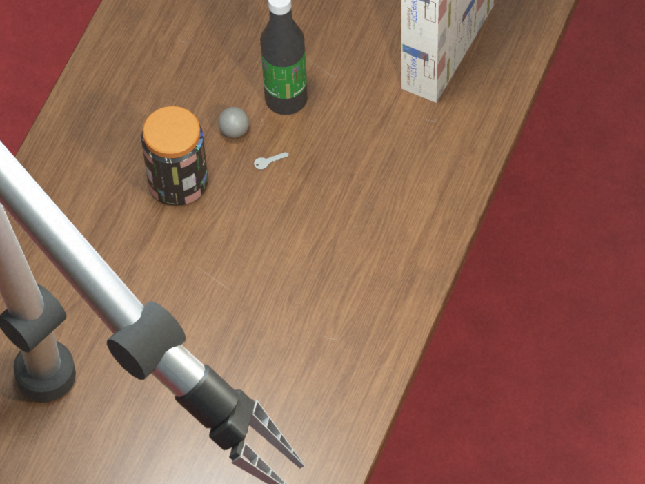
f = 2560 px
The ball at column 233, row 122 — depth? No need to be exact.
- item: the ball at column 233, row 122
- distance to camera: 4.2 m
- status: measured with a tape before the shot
4.2 m

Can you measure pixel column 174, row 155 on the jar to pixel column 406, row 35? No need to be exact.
About 0.4 m

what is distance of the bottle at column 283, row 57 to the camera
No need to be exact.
About 4.1 m

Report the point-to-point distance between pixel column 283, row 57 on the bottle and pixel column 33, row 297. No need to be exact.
About 0.6 m

